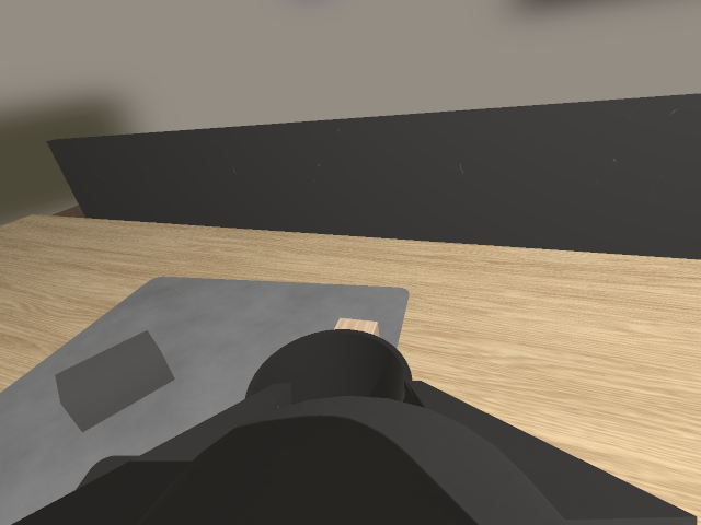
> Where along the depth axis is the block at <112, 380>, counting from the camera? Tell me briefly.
Maybe 26.7 cm.
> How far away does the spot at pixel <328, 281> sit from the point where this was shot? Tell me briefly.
Somewhere near 40.2 cm.
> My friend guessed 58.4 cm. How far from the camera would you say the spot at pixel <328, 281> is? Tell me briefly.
Somewhere near 40.2 cm.
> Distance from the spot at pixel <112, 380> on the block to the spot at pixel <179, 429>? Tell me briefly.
Looks like 6.3 cm.
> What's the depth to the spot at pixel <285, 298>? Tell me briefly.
About 38.4 cm.
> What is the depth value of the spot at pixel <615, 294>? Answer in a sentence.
I'd estimate 32.3 cm.
